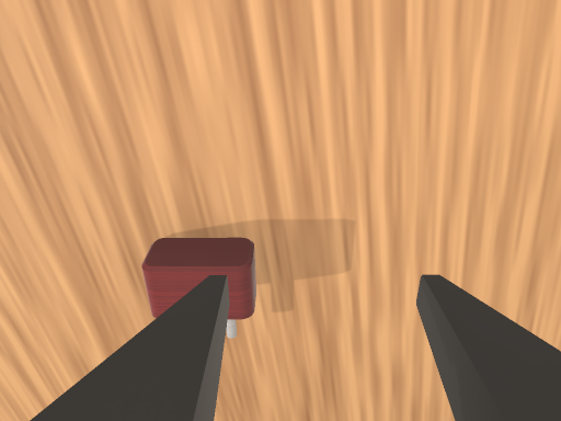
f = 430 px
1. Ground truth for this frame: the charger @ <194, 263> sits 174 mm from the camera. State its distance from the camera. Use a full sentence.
Measured from the camera, the charger @ <194, 263> is 174 mm away.
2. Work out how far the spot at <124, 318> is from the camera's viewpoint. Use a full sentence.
The spot at <124, 318> sits 217 mm from the camera.
